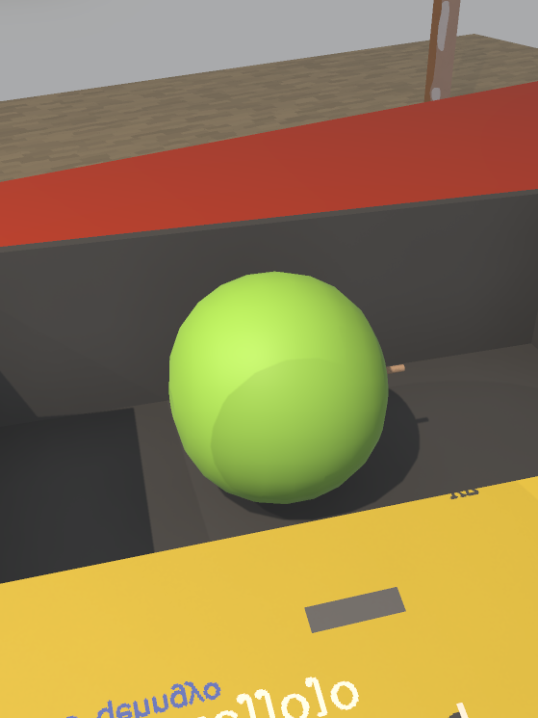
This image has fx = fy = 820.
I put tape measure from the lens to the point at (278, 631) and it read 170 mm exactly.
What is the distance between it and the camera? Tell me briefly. 170 mm, going by the figure you gave.
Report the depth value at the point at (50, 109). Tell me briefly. Depth: 4333 mm.
